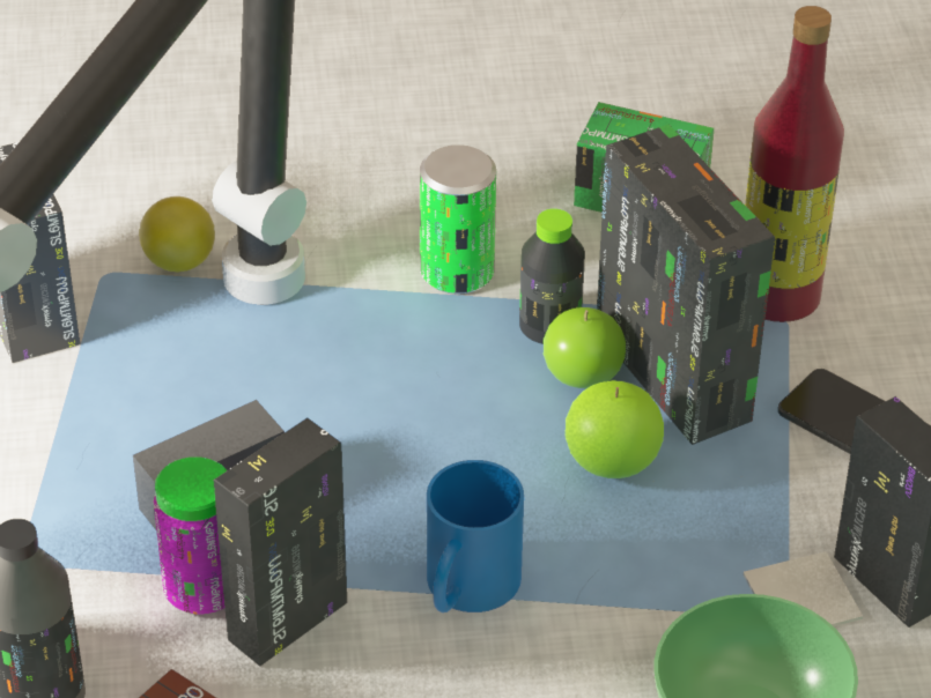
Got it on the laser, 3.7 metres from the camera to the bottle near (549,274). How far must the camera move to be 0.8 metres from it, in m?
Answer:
2.9 metres
